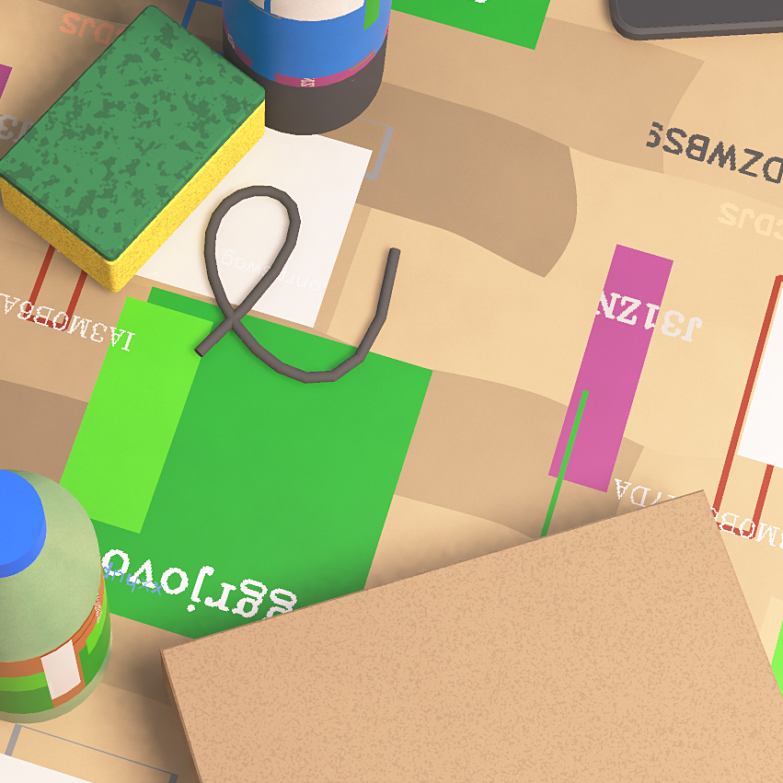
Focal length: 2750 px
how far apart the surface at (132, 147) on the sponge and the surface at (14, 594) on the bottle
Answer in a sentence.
I get 8.1 inches.
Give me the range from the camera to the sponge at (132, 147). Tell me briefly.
Roughly 38.3 inches from the viewpoint.
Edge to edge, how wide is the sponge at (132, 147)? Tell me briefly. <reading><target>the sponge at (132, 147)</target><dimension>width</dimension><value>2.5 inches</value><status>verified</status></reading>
2.5 inches
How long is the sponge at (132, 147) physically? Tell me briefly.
3.6 inches end to end.
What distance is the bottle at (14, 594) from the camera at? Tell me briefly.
33 inches from the camera.
